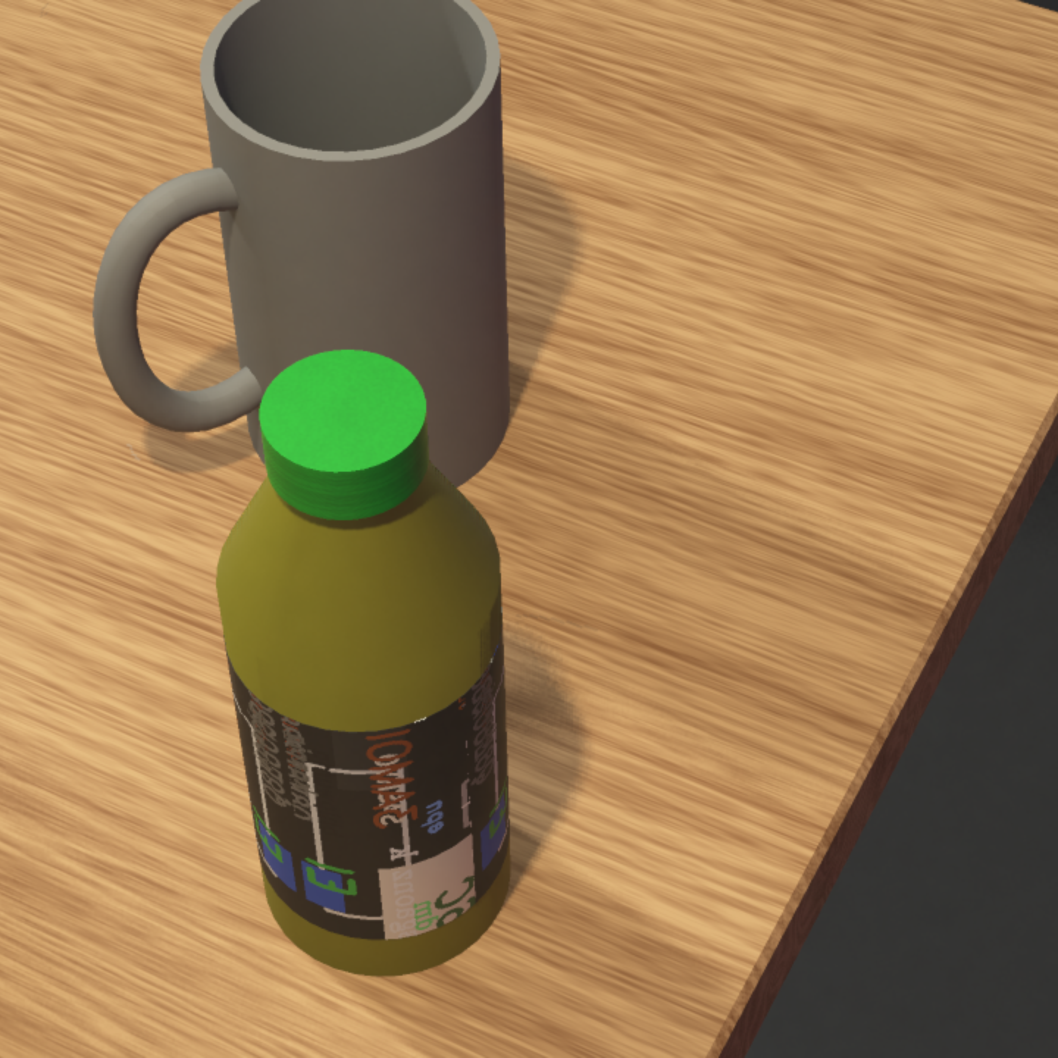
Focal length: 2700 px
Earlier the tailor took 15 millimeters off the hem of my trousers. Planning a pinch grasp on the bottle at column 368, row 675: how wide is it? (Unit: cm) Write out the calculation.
Depth ≈ 52.1 cm
Endpoints: (230, 669), (503, 657)
Span in the image = √((503 − 230)² + (669 − 657)²) = 273 px
True span = depth × span in the image / focal length = 52.1 × 273 / 2700 = 5.3 cm
